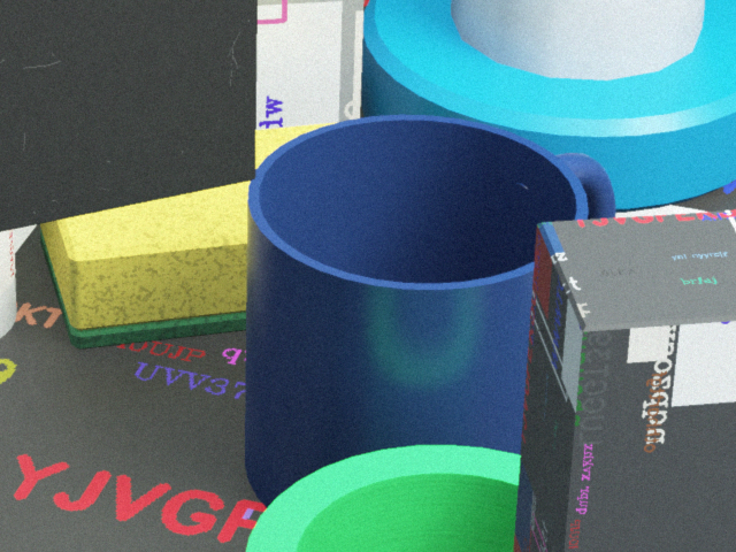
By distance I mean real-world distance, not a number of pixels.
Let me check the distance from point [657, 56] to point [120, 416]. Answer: about 0.228 m
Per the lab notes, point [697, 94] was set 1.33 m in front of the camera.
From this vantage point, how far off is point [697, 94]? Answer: 1.33 m
